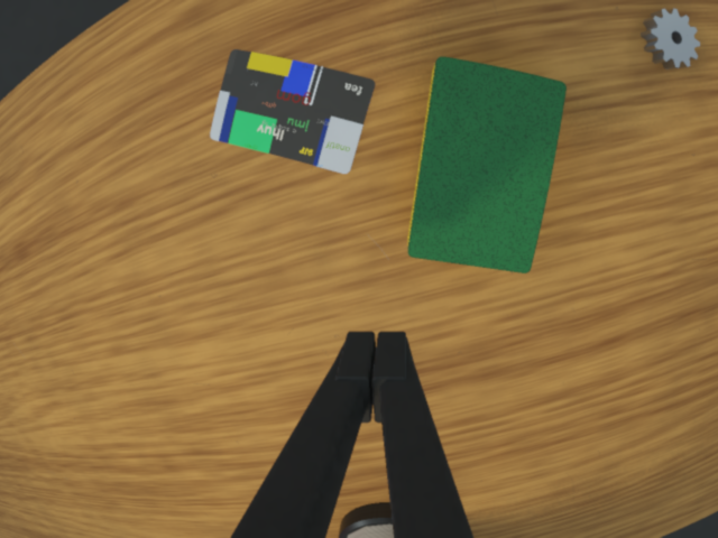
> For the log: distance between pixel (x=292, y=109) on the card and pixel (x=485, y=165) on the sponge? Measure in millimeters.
108
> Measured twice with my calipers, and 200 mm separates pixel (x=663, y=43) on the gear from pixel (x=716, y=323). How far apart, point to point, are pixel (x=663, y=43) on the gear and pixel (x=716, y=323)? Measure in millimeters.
200
